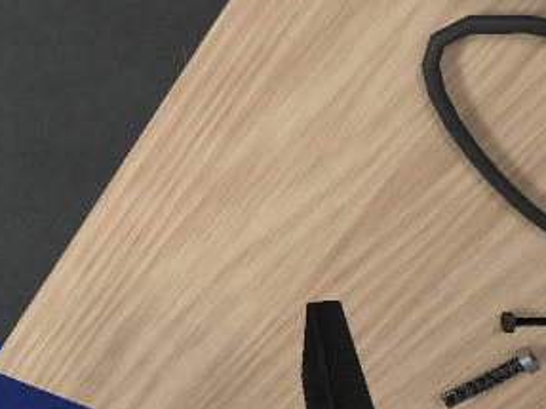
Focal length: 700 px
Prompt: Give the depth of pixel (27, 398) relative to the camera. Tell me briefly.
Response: 1.557 m or so.

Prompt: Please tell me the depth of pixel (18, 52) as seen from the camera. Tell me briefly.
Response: About 0.245 m from the camera.

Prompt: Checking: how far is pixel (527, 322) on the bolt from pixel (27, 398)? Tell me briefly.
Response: I'd say 1.45 m.

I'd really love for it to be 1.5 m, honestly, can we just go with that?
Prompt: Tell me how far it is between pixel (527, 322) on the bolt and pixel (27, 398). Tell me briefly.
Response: My estimate is 1.45 m.

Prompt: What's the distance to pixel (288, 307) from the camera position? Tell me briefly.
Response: The camera is 0.325 m from pixel (288, 307).

